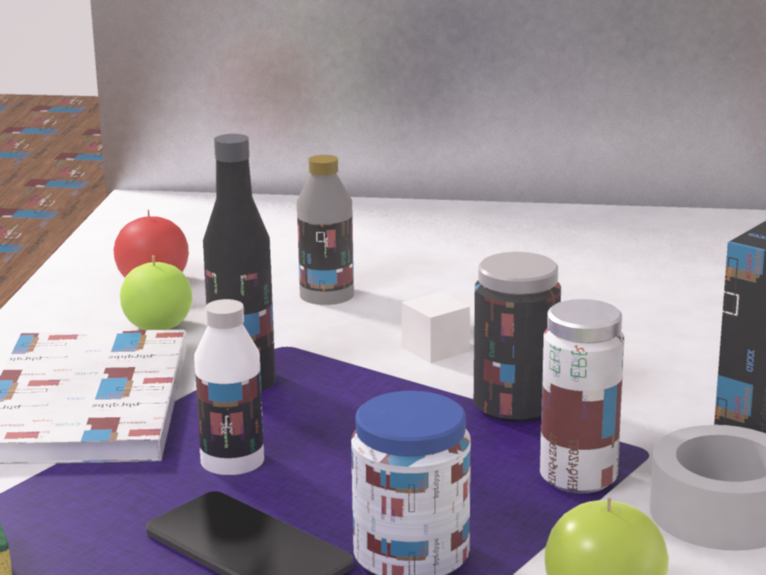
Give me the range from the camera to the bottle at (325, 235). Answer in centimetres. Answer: 157 cm.
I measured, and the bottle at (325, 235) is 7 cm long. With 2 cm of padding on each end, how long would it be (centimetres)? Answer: 11 cm.
